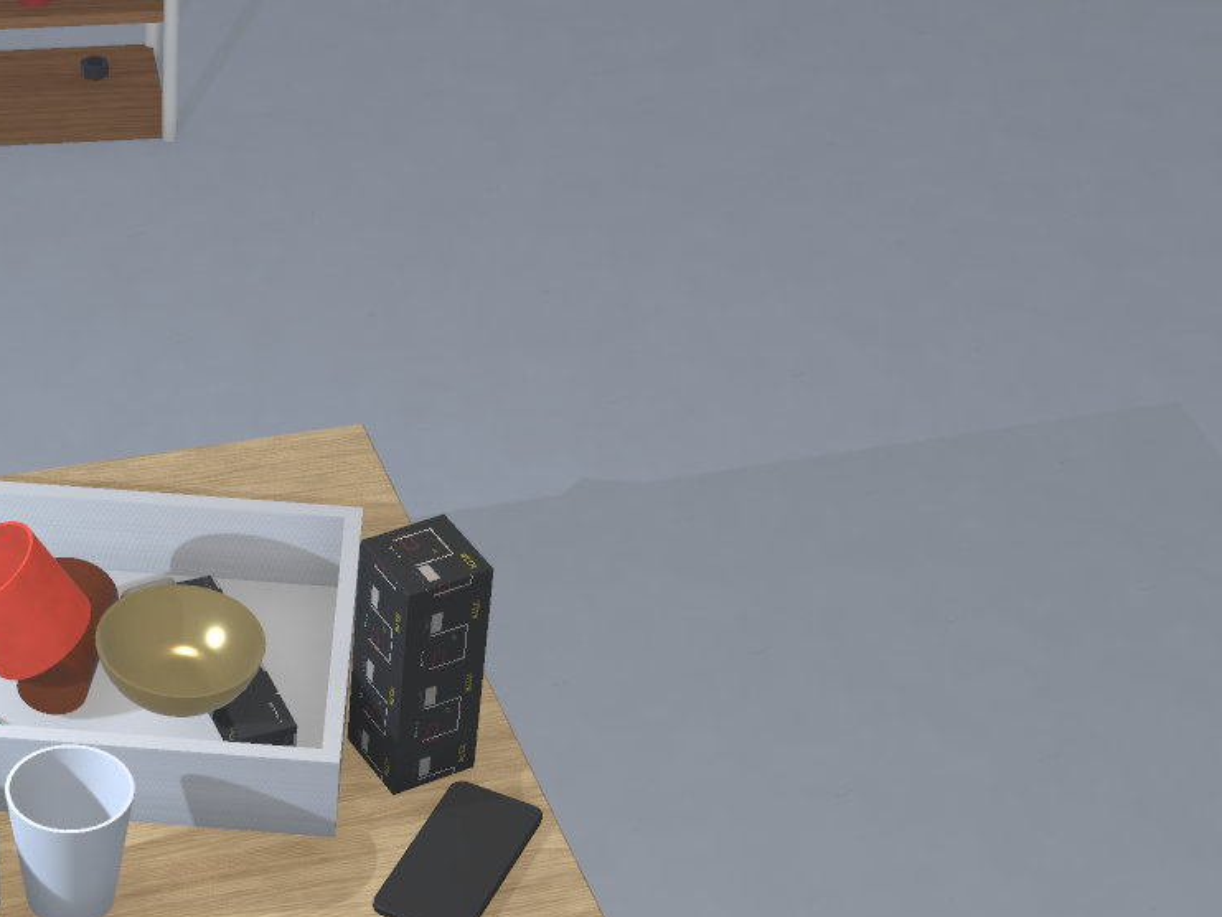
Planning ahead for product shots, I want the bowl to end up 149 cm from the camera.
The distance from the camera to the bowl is 262 cm.
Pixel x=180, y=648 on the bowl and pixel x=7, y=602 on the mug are 17 cm apart.
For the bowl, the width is 13 cm.
